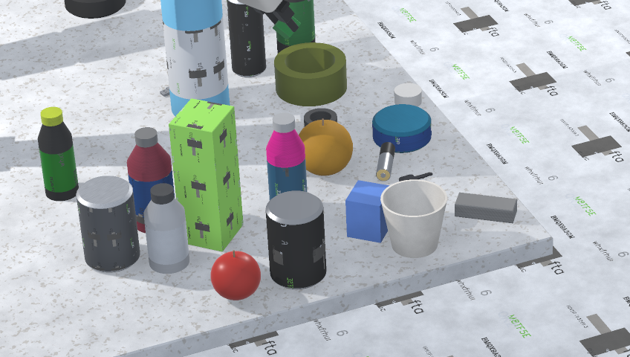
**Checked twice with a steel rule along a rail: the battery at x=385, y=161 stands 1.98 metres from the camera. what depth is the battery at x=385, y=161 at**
1.98 metres.

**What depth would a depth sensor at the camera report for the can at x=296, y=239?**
1.79 metres.

